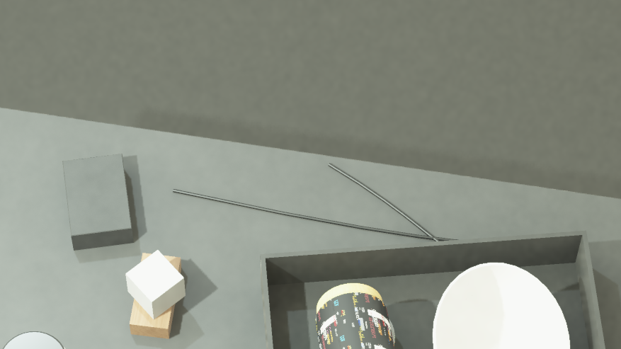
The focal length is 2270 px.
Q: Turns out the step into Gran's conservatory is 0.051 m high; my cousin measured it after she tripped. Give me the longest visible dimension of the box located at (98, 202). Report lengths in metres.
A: 0.11 m.
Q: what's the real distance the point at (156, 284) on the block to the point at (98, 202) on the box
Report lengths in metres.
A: 0.15 m.
